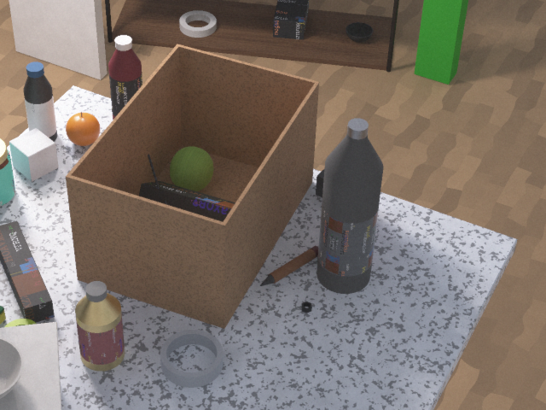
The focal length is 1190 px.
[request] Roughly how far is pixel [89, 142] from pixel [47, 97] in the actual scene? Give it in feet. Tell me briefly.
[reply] Just about 0.4 feet.
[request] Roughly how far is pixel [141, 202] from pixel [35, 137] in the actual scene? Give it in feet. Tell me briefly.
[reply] Around 1.4 feet, point to point.
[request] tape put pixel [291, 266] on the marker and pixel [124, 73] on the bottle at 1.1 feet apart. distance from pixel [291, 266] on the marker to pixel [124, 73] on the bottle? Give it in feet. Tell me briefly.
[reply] Based on your figure, 1.1 feet.
